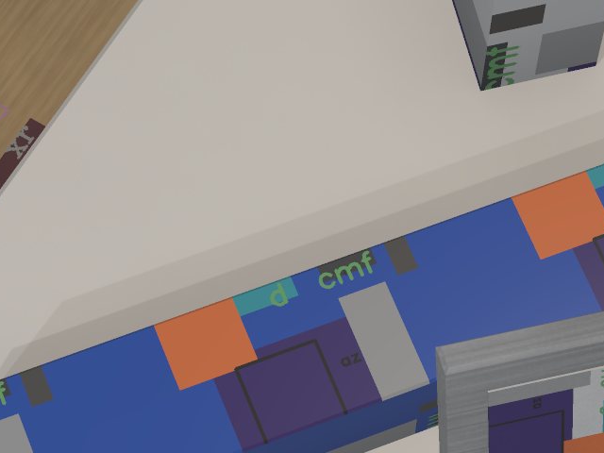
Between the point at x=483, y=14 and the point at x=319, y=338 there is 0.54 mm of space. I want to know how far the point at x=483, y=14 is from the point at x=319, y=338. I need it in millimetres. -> Roughly 111 mm. The 0.54 mm figure must have the wrong number or unit.
